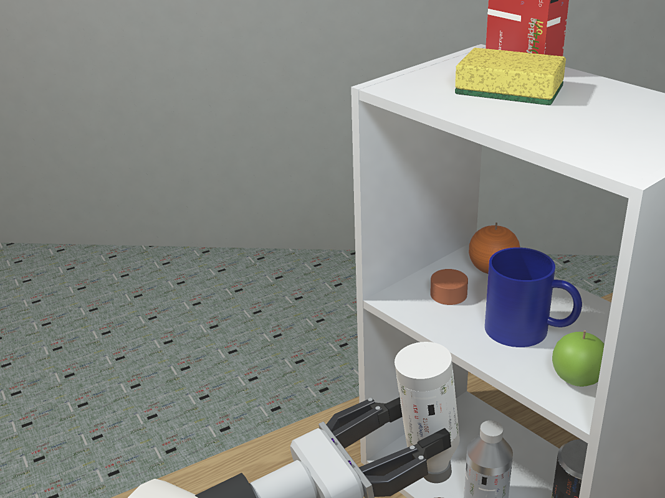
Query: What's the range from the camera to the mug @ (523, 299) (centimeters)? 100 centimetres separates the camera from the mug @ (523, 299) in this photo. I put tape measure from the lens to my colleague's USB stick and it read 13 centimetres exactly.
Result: 100 centimetres
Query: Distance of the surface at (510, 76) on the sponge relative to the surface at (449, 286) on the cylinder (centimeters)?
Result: roughly 32 centimetres
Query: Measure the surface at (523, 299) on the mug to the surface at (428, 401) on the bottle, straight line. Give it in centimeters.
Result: roughly 27 centimetres
